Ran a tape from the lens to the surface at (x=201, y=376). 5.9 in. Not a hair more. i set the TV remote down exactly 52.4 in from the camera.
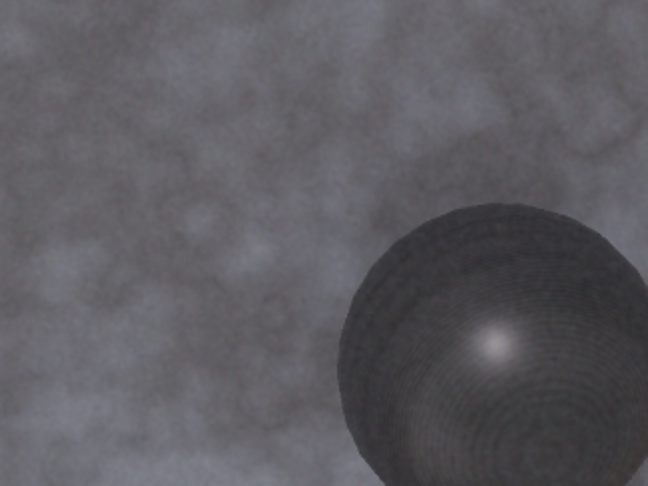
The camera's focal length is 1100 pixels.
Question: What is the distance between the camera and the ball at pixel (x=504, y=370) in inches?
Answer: approx. 4.4 in

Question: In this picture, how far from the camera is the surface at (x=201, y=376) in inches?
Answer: 5.9 in

